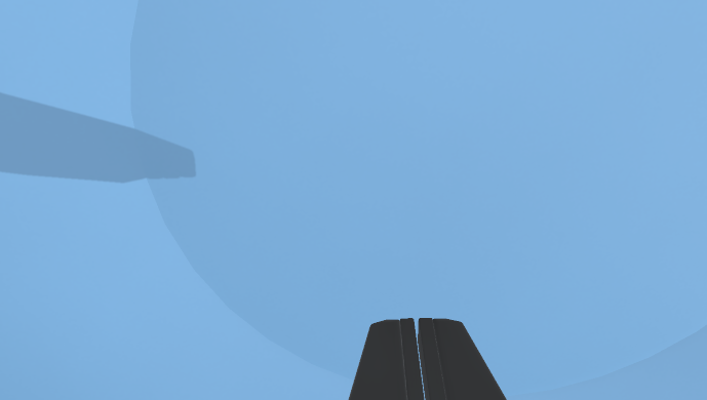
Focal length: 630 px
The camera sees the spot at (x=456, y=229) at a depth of 0.128 meters.
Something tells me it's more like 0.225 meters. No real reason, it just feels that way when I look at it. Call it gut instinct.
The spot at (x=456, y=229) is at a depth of 0.128 meters.
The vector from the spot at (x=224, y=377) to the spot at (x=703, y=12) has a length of 0.12 meters.
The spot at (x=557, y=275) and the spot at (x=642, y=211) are 0.022 meters apart.
